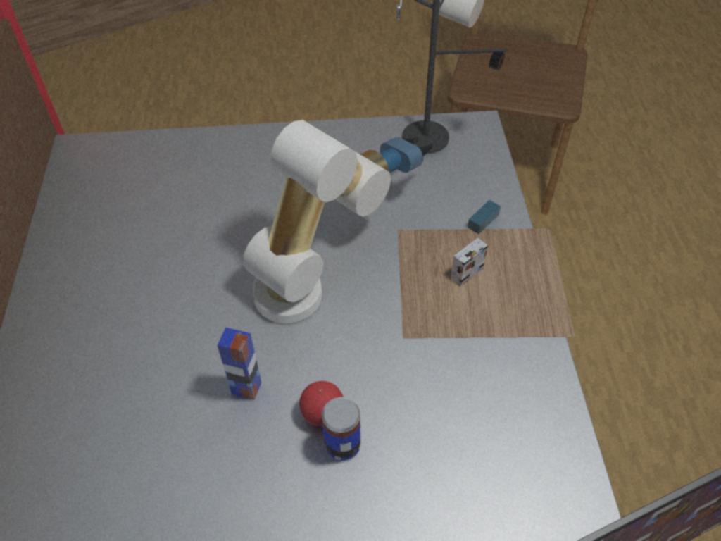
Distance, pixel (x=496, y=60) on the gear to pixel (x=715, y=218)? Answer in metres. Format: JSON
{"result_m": 1.54}

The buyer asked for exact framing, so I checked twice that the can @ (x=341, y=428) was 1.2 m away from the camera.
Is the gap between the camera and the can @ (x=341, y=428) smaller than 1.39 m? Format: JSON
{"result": true}

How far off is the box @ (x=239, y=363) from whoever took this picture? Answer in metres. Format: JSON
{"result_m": 1.27}

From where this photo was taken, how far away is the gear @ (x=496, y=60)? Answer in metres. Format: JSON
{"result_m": 1.54}

